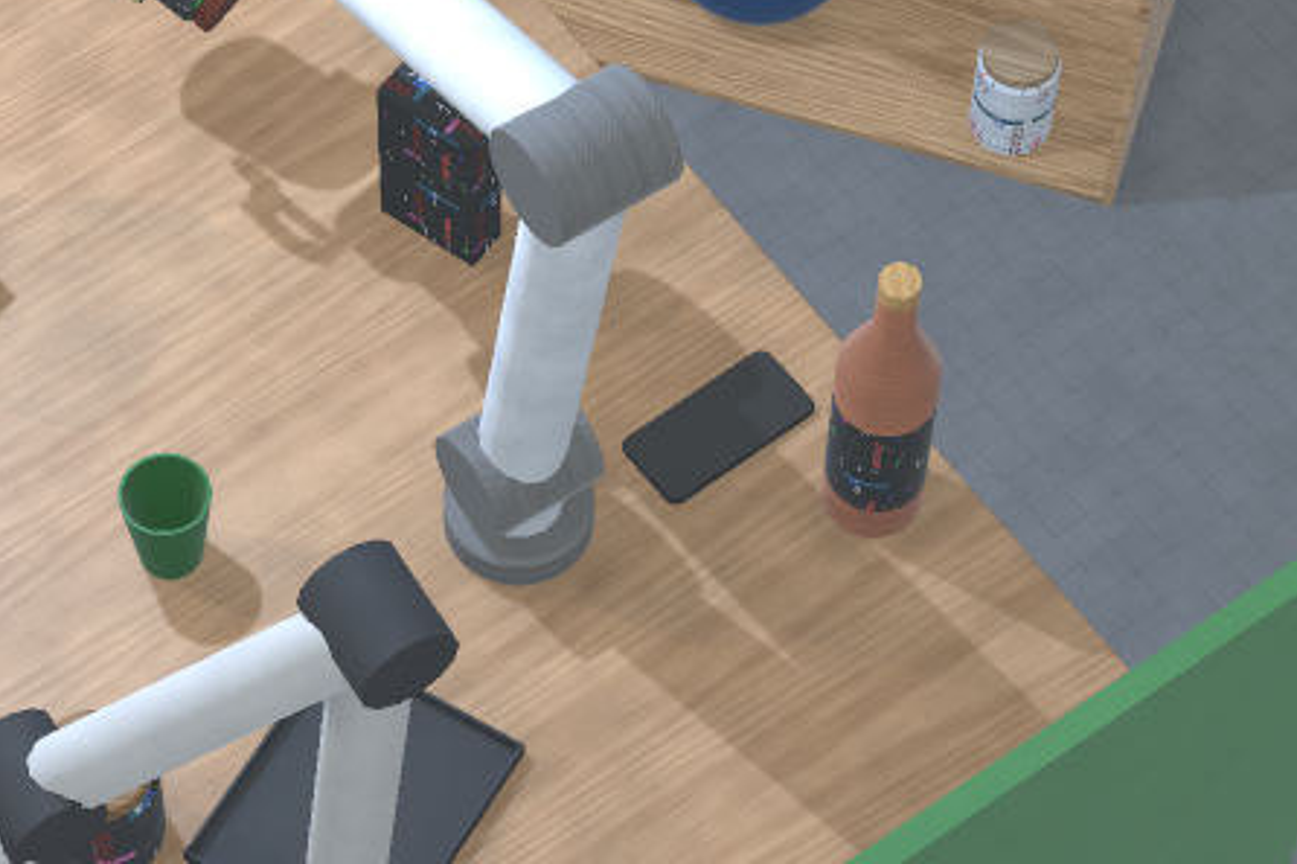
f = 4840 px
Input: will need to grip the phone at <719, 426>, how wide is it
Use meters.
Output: About 0.06 metres.
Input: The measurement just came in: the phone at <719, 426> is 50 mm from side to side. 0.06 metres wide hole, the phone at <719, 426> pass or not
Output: Yes.
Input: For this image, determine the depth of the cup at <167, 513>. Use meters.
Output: About 2.79 metres.
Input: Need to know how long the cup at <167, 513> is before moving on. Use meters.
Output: About 0.07 metres.
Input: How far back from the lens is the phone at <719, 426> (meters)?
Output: About 2.84 metres.
